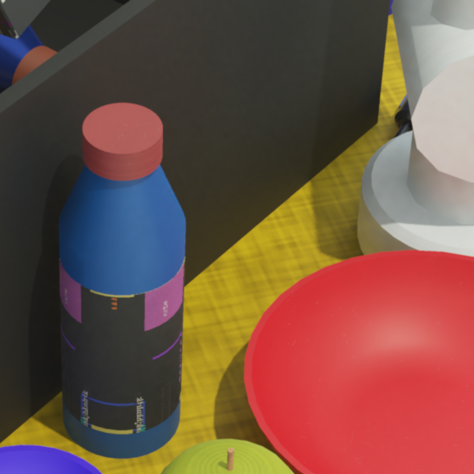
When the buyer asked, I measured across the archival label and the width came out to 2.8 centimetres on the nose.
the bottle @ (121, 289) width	4.8 centimetres
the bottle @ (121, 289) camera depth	86.2 centimetres
